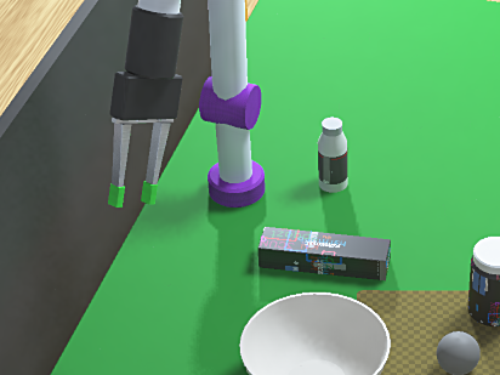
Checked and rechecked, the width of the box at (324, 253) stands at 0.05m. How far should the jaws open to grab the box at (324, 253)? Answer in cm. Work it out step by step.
Physical size = 5.0 cm (given)
There's nothing to calculate: the width is 5.0 cm.
